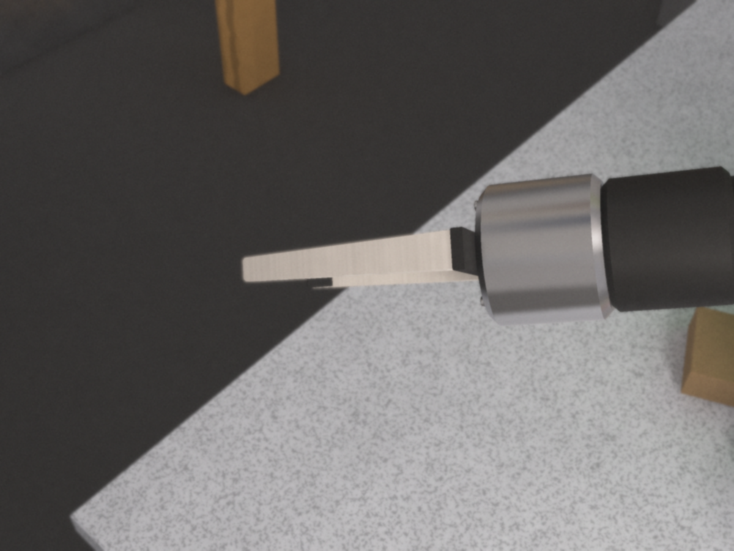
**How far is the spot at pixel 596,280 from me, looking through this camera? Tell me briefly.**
The spot at pixel 596,280 sits 39.2cm from the camera.

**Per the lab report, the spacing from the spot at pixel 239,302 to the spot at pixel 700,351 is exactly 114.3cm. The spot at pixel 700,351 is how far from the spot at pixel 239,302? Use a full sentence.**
The direct distance between the spot at pixel 239,302 and the spot at pixel 700,351 works out to 114.3cm.

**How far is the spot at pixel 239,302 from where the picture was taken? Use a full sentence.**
The distance between the lens and the spot at pixel 239,302 is 182.8cm.

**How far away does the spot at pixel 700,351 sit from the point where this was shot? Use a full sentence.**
Along the camera's viewing axis, the spot at pixel 700,351 is 82.2cm out.

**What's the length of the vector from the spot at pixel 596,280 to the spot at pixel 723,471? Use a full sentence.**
The segment joining the spot at pixel 596,280 and the spot at pixel 723,471 has a length of 46.4cm.

